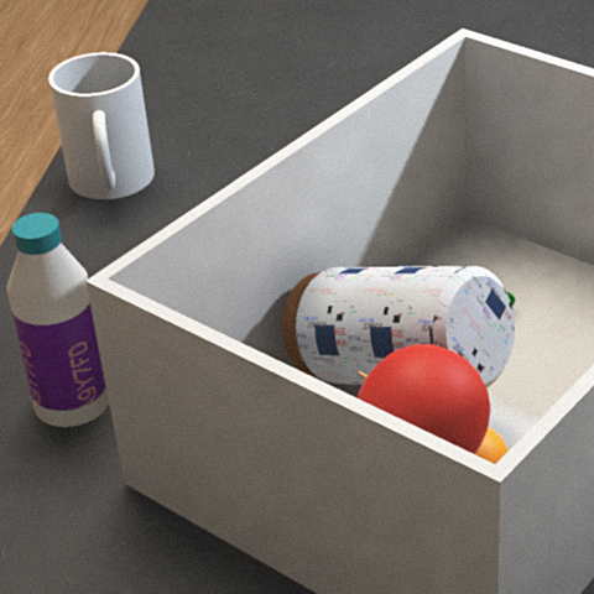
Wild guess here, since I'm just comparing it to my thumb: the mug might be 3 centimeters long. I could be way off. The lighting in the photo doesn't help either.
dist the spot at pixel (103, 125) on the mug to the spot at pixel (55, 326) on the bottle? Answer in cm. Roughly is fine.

27

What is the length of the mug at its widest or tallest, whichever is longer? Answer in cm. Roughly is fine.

13

